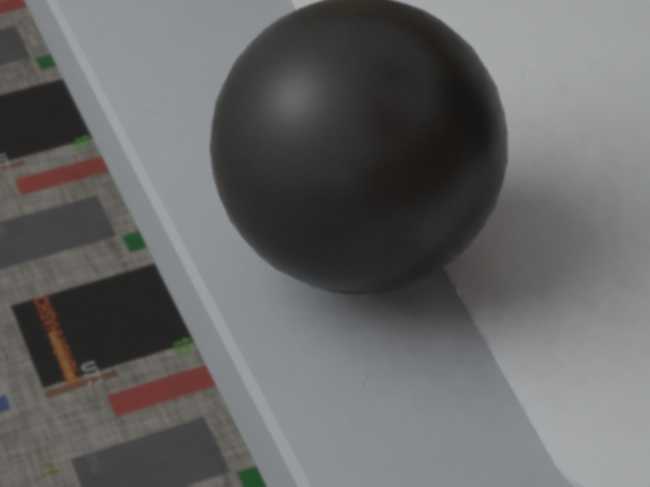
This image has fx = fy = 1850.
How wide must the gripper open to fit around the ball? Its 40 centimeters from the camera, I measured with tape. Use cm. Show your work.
Depth = 40.0 cm (given)
Endpoints: (253, 39), (464, 250)
Size in pixels = sqrt((464 - 253)**2 + (250 - 39)**2) = 298 px
True size = depth * size in pixels / focal length = 40.0 * 298 / 1850 = 6.4 cm
